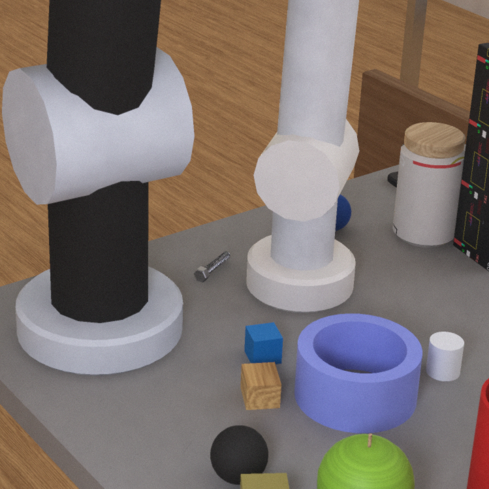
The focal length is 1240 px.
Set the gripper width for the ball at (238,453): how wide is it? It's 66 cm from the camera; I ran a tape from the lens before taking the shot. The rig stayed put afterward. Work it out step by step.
Depth = 66.0 cm (from the question)
Edge pixels: (213, 467), (264, 440)
Apparent span = √((264 − 213)² + (467 − 440)²) = 58 px
Physical span = depth × apparent span ÷ focal length = 66.0 × 58 ÷ 1240 = 3.1 cm
